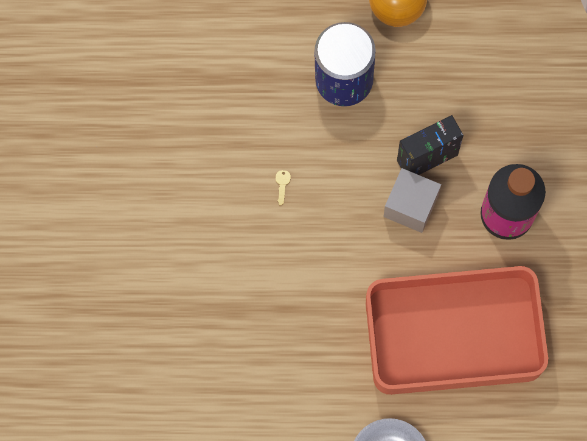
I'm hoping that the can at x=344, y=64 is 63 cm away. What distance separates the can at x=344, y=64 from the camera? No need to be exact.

188 cm

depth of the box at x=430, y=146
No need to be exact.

188 cm

